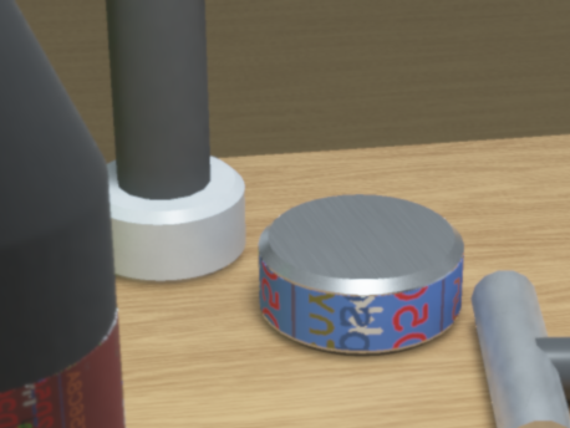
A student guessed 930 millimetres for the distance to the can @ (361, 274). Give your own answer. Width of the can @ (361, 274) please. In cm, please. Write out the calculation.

Depth ≈ 68.2 cm
Edge pixels: (259, 275), (462, 275)
Size in pixels = 462 − 259 = 203 px
Focal length ≈ 1680 px
Real size = depth × size in pixels / focal length = 68.2 × 203 / 1680 = 8.2 cm
